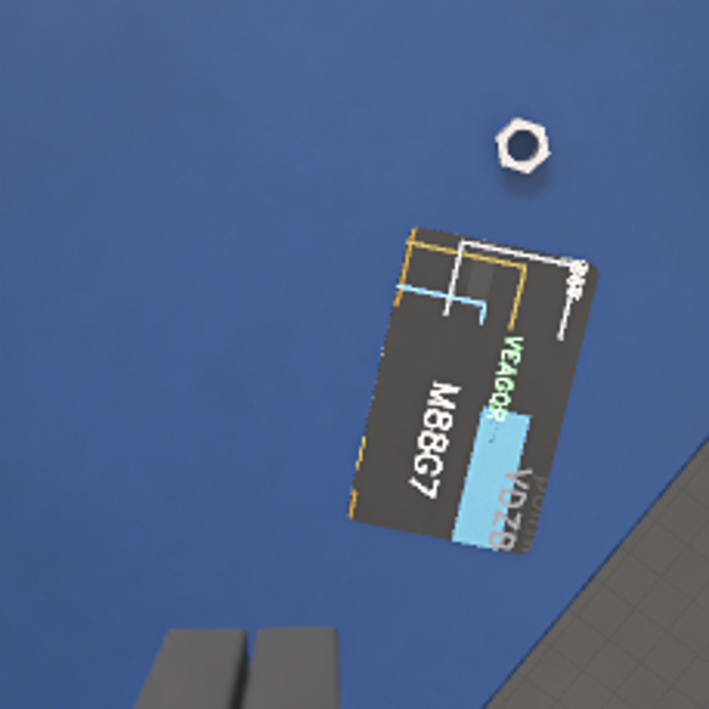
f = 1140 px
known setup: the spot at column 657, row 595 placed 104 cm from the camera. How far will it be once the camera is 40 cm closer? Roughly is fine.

That comes to 64 cm.

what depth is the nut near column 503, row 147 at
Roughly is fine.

Along the camera's viewing axis, the nut near column 503, row 147 is 30 cm out.

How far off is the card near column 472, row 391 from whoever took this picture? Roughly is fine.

The camera sees the card near column 472, row 391 at a depth of 32 cm.

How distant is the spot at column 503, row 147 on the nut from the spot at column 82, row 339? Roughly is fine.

The Euclidean distance from the spot at column 503, row 147 on the nut to the spot at column 82, row 339 measures 13 cm.

